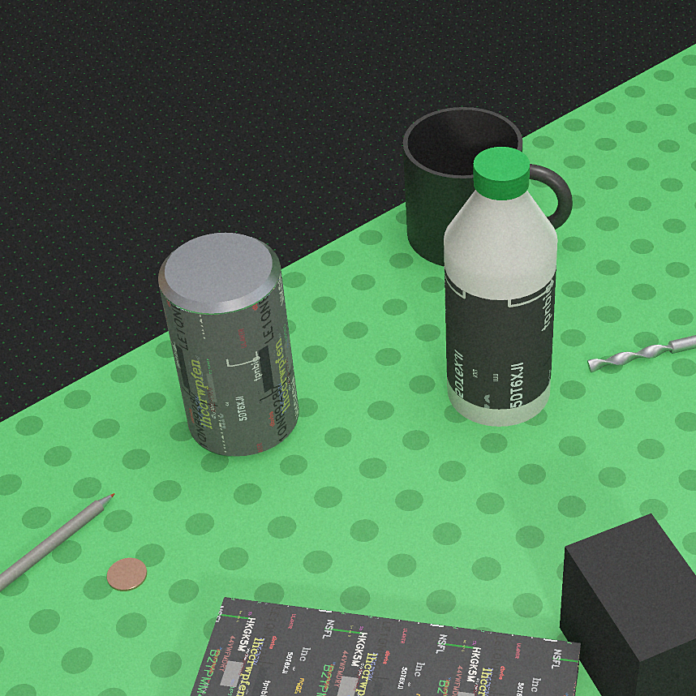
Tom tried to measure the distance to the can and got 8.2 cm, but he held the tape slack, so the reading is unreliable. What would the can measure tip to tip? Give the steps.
Distance from the camera ~ 81.9 cm
Edge pixels: (211, 233), (255, 455)
Apparent size = sqrt((255 - 211)**2 + (455 - 233)**2) = 226 px
Focal length ~ 1440 px
Physical size = distance from the camera * apparent size / focal length = 81.9 * 226 / 1440 = 12.9 cm
